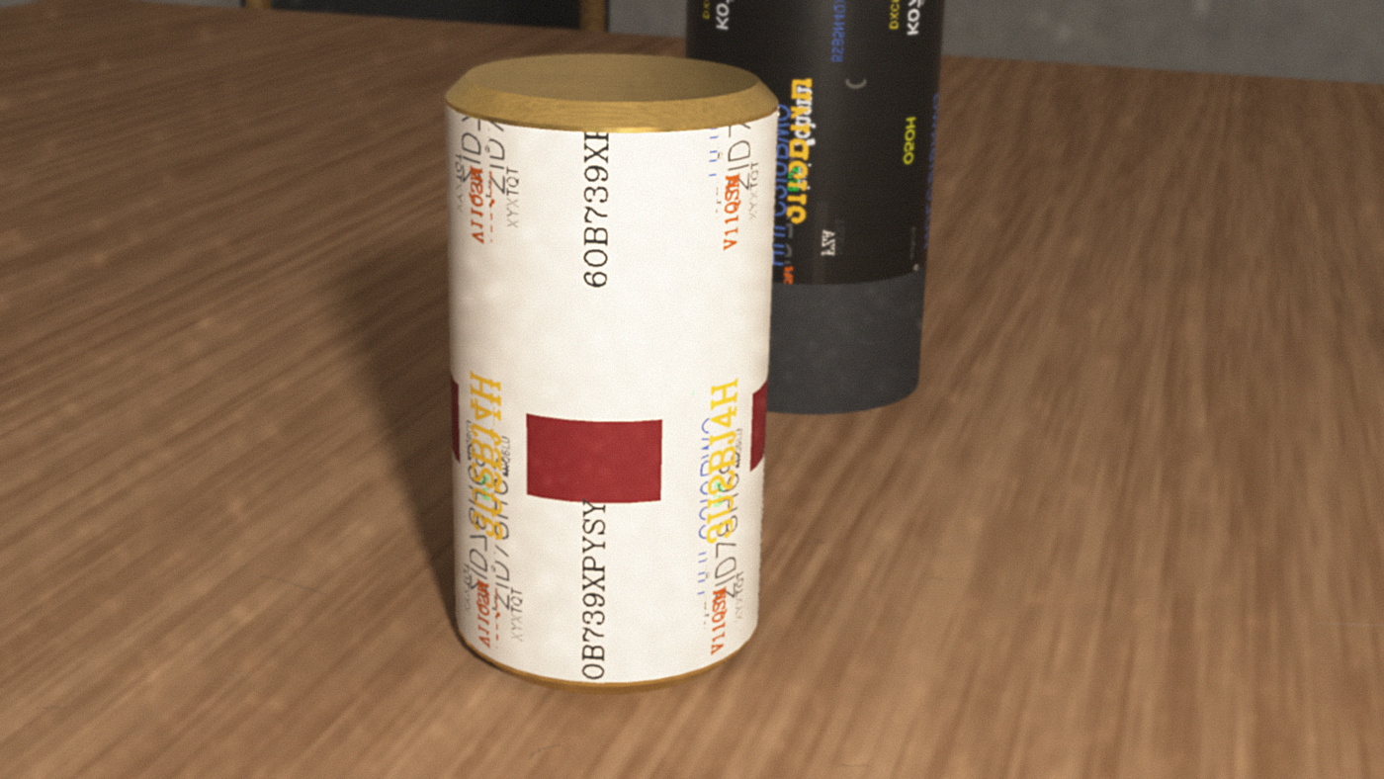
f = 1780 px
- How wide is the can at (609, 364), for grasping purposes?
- approx. 6.4 centimeters
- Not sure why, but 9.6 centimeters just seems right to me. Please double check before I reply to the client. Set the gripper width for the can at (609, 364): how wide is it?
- approx. 6.4 centimeters
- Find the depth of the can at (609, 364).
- approx. 33.8 centimeters
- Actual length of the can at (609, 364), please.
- approx. 13.1 centimeters
